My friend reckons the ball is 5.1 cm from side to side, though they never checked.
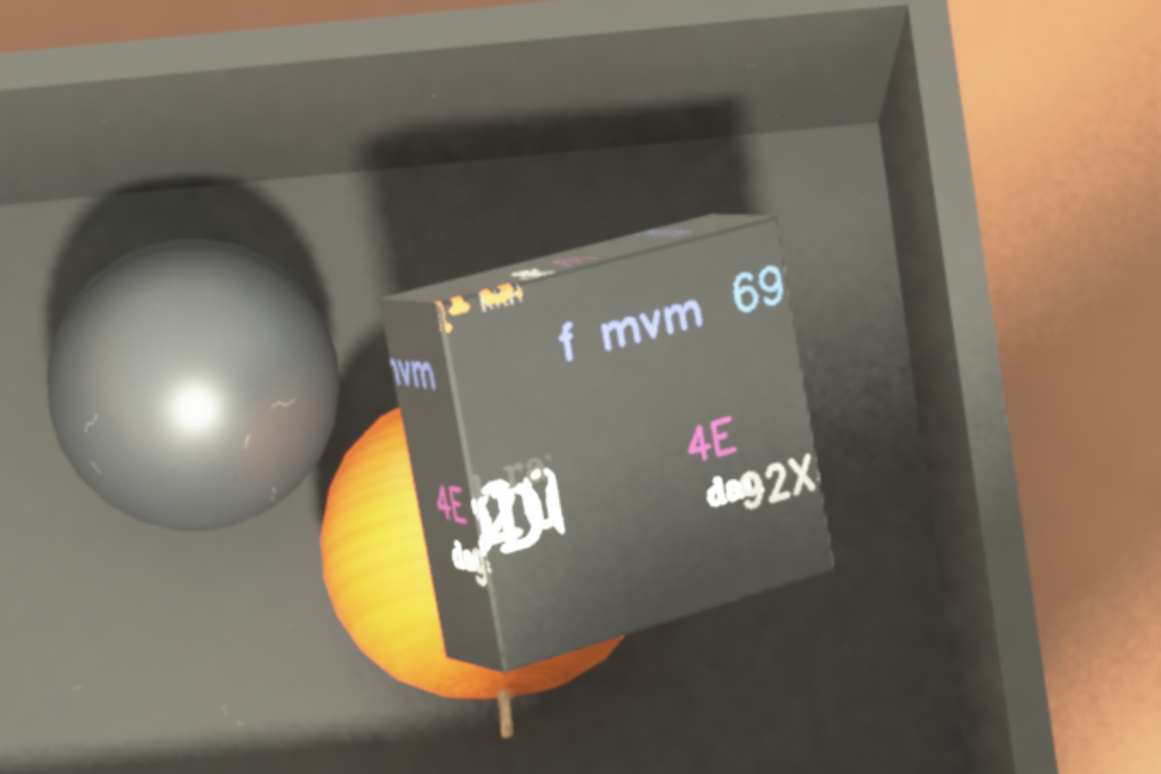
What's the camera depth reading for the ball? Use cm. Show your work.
Real span ≈ 6.5 cm
Opposite edges: (64, 320), (323, 450)
Apparent span = √((323 - 64)² + (450 - 320)²) = 290 px
Focal length ≈ 3570 px
Distance from the camera = focal length · real span / apparent span = 3570 · 6.5 / 290 = 80.0 cm
